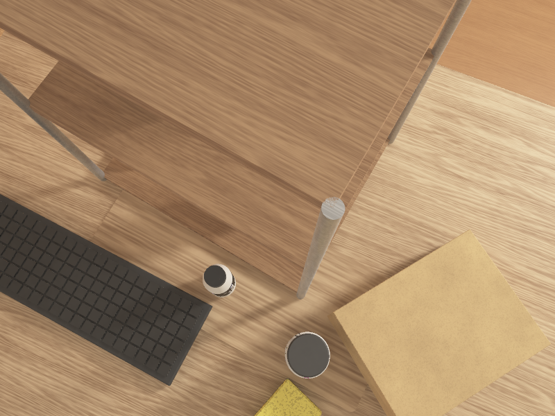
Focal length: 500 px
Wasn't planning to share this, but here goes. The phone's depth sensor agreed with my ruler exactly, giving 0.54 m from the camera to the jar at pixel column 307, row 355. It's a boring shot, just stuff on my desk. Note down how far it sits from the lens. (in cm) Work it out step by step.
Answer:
Depth = 54.0 cm (your figure)
Answer: 54.0 cm
